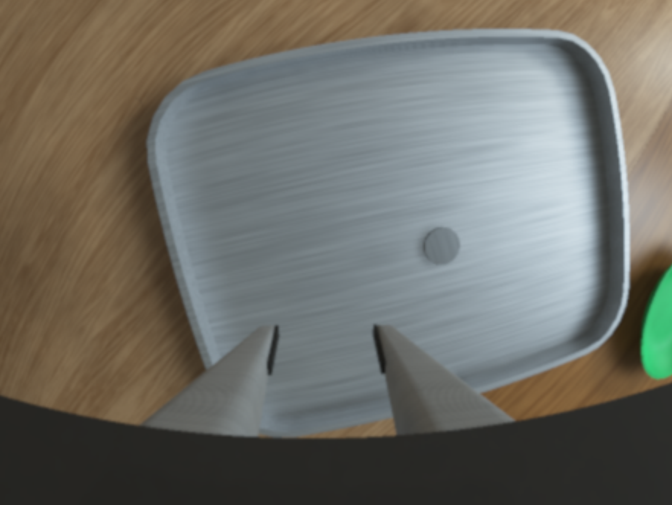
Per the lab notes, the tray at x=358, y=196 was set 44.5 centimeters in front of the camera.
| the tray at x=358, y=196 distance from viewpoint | 44.5 centimeters |
